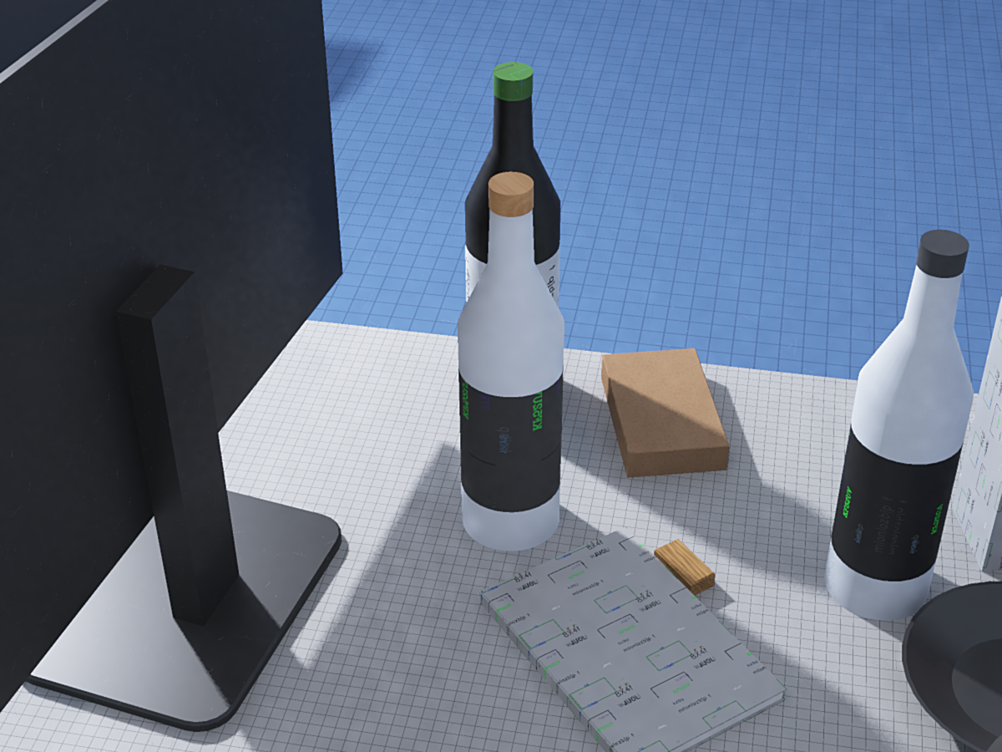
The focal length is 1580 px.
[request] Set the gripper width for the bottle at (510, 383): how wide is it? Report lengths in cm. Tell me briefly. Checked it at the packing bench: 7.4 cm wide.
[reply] 7.4 cm
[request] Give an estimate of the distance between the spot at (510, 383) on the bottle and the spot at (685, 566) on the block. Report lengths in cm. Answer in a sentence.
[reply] It comes to 19.9 cm.
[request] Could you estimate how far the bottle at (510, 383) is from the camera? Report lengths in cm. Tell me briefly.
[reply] 110.6 cm from the camera.
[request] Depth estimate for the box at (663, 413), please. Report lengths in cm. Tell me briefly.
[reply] 129.3 cm from the camera.
